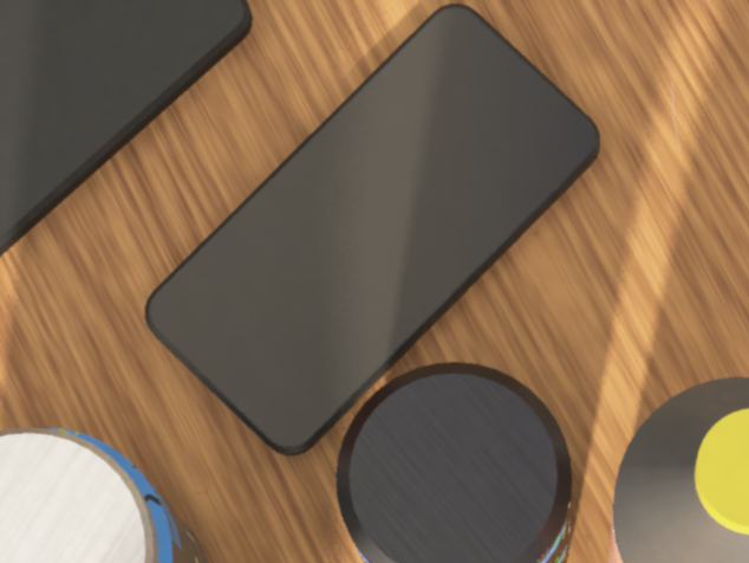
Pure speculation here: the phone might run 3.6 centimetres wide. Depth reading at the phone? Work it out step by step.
Real span ≈ 7.1 cm
Endpoints: (295, 150), (451, 305)
Span in pixels = √((451 − 295)² + (305 − 150)²) = 220 px
Focal length ≈ 3270 px
Depth = focal length × real span ÷ span in pixels = 3270 × 7.1 ÷ 220 = 105.5 cm
